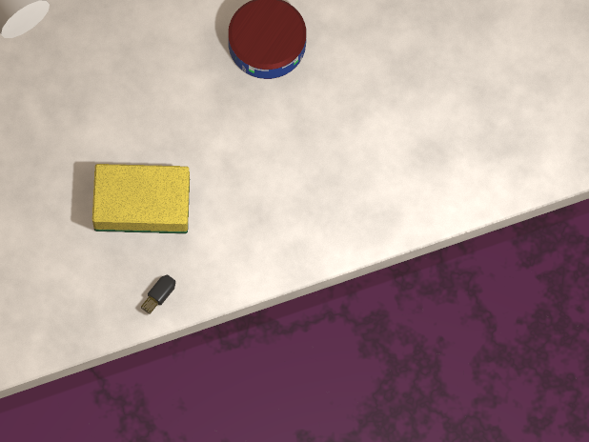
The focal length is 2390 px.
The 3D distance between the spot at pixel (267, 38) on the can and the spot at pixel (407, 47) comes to 0.5 feet.
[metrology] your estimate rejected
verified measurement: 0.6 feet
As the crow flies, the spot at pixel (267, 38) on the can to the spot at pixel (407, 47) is 0.6 feet.
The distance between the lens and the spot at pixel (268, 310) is 12.7 feet.
